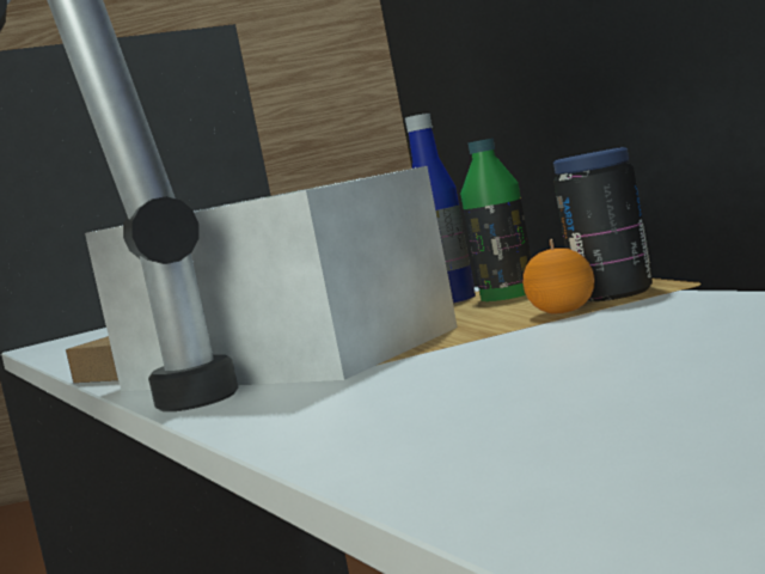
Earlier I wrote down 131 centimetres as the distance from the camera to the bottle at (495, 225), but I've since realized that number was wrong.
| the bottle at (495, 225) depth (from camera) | 119 centimetres |
